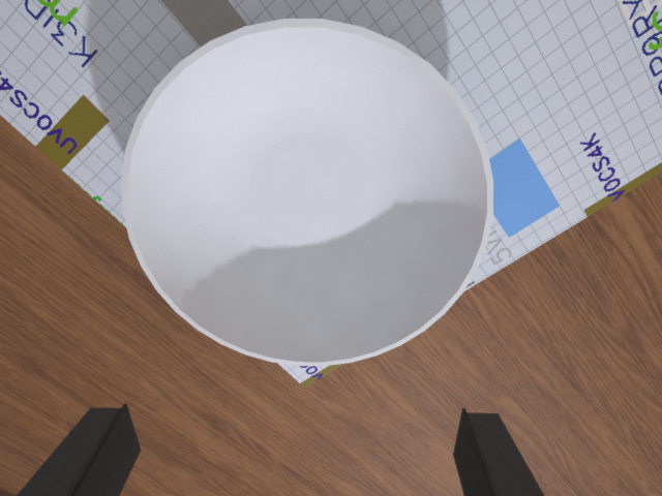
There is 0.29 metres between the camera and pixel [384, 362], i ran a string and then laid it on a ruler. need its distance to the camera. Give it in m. 0.29 metres
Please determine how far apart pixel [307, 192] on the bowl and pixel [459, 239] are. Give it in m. 0.084 metres
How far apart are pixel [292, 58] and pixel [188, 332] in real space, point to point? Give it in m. 0.187 metres
